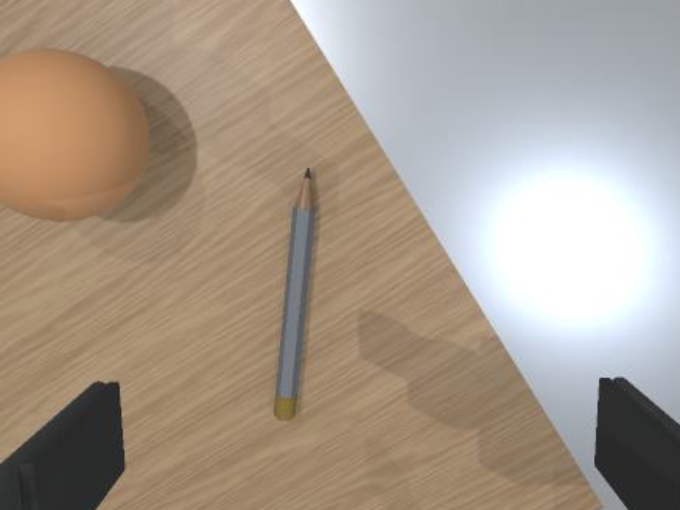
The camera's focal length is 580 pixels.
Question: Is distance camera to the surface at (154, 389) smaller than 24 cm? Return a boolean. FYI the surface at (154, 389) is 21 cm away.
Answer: true

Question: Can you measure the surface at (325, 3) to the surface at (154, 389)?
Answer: I get 14 cm.

